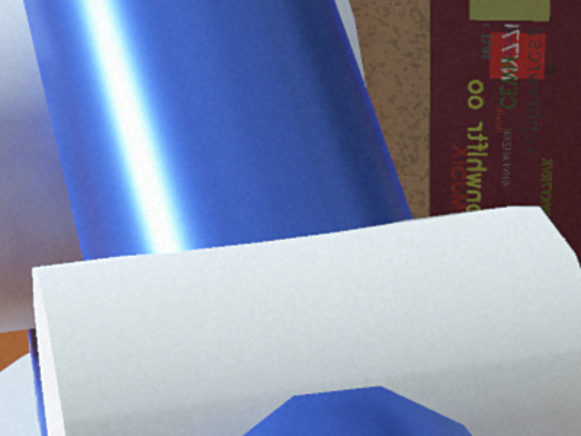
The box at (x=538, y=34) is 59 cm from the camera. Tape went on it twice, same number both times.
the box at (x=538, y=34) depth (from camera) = 59 cm
